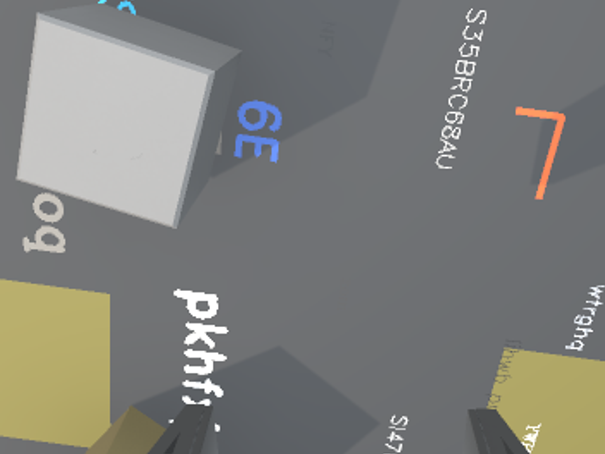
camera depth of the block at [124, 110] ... 11.9 centimeters
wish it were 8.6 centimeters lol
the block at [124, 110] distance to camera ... 11.9 centimeters
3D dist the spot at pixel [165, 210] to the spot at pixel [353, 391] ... 8.4 centimeters
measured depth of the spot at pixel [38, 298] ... 17.4 centimeters
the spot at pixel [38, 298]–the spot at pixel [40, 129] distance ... 6.9 centimeters
